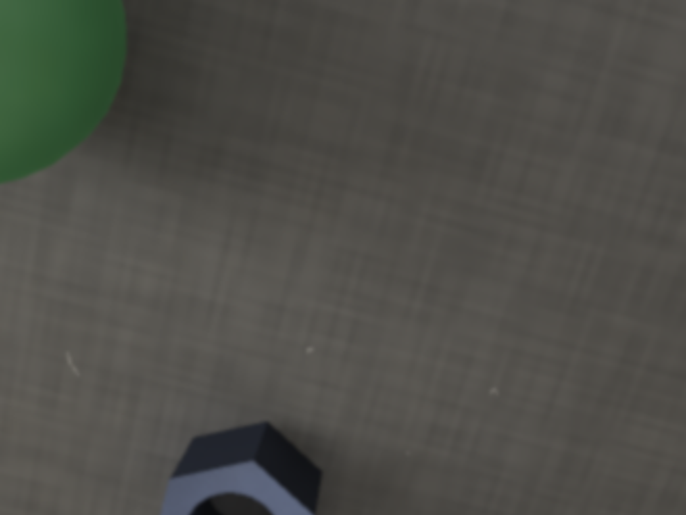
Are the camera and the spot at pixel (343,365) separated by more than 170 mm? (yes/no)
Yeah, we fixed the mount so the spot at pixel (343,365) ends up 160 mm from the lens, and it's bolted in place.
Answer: No.
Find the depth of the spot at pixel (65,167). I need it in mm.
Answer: 152 mm.
